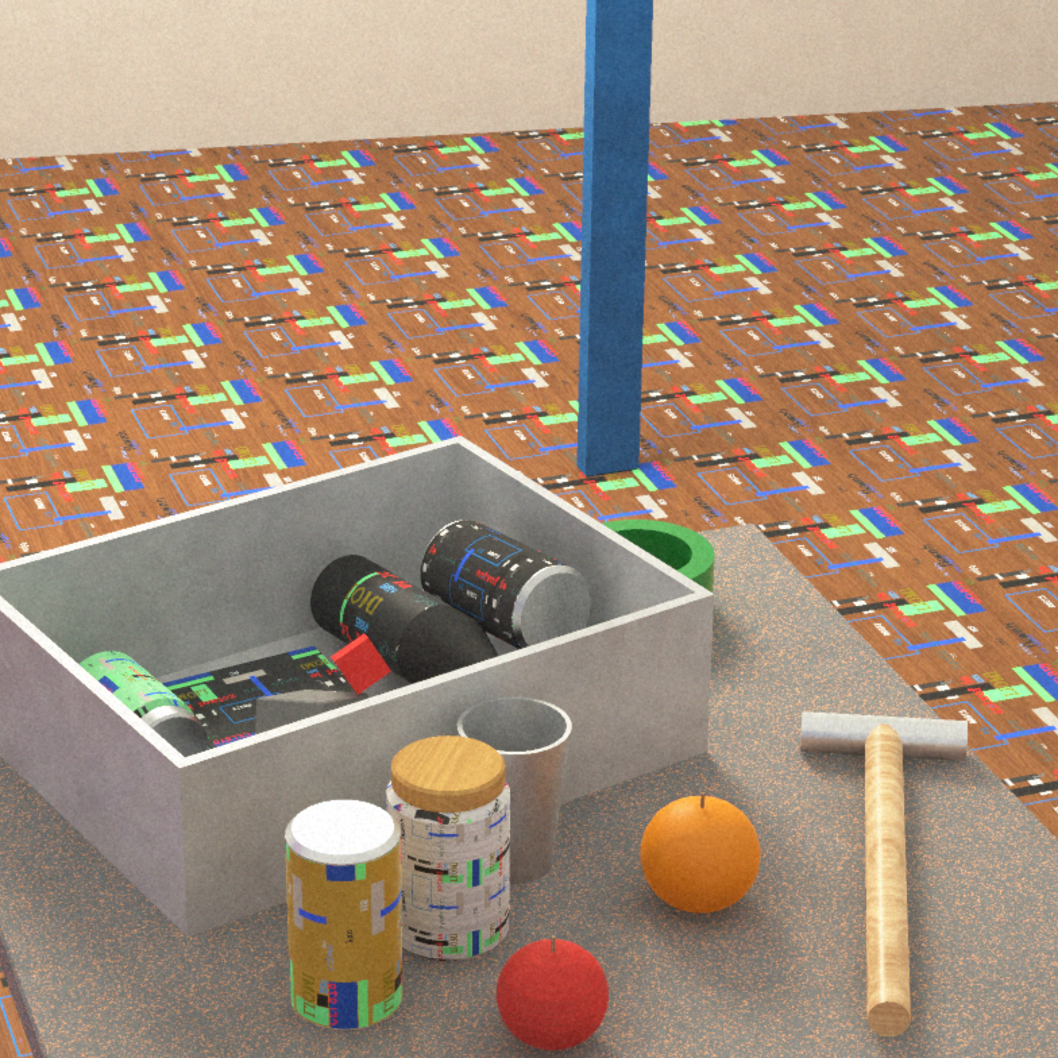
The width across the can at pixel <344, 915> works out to 0.06m.
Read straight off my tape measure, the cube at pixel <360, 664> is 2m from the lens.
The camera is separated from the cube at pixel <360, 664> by 2m.
